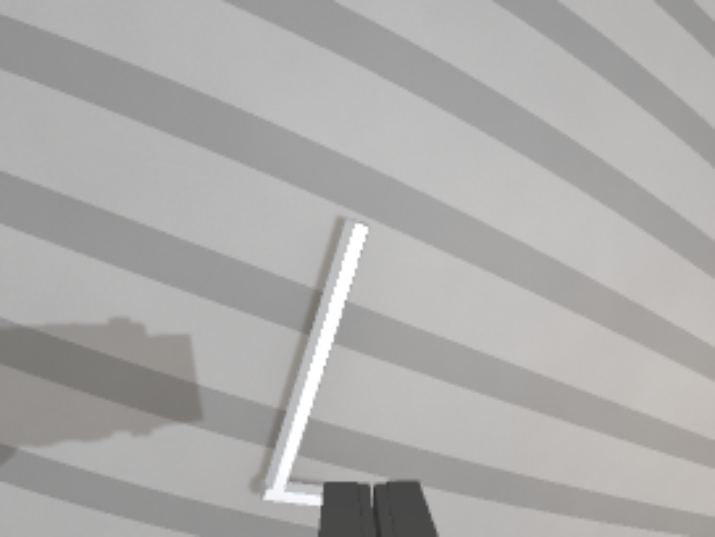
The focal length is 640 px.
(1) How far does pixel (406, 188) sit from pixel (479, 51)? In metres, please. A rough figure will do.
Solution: Roughly 0.04 m
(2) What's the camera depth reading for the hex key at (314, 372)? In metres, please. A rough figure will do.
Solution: Roughly 0.16 m
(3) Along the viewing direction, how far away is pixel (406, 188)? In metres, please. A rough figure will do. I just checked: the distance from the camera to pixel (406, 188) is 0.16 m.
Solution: 0.16 m
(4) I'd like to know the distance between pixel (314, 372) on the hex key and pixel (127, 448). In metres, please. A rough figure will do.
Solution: Roughly 0.05 m
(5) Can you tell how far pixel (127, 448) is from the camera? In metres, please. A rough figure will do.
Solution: Roughly 0.15 m
